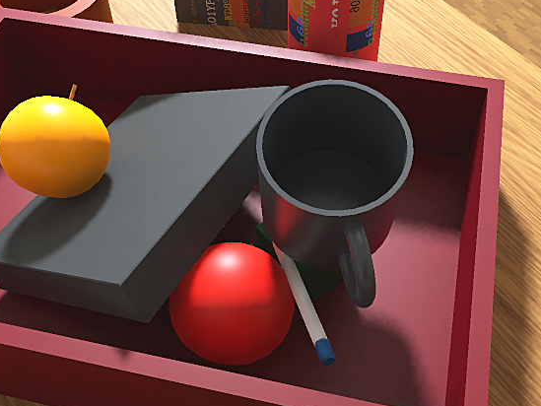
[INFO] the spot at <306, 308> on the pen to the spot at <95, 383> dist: 119 millimeters
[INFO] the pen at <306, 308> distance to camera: 391 millimeters
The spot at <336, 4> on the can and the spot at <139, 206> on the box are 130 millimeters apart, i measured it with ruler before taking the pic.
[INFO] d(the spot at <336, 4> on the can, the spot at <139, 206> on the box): 130 millimeters
